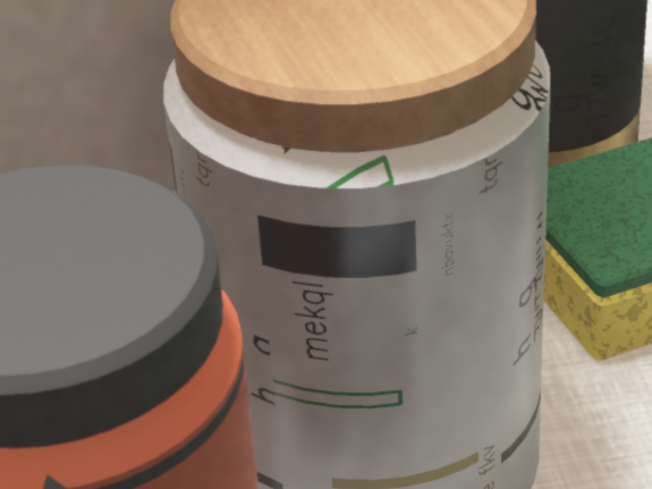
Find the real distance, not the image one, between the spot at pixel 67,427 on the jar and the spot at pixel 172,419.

Around 1.9 cm.

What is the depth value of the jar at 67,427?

Around 25.3 cm.

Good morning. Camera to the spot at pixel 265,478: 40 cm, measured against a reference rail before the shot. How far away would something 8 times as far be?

320 cm.

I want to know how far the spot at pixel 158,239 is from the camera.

Around 27.3 cm.

